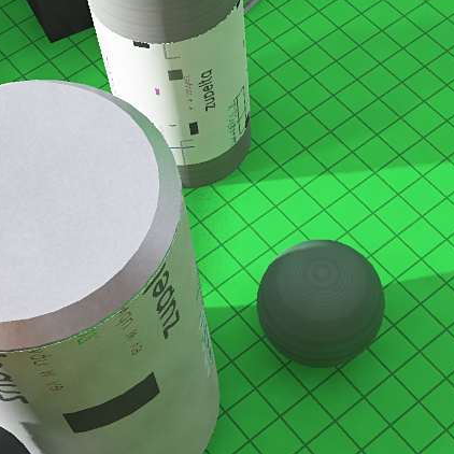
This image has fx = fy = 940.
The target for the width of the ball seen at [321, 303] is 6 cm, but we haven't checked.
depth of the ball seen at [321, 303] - 27 cm
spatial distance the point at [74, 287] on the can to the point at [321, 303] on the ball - 11 cm
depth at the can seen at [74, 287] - 18 cm
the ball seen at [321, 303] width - 4 cm
